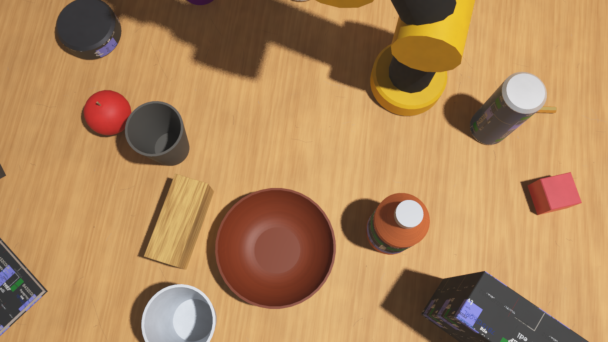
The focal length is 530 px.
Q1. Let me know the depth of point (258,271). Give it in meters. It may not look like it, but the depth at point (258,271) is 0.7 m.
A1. 0.7 m

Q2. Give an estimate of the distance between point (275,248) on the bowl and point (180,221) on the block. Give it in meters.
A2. 0.13 m

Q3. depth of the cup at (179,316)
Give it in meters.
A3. 0.687 m

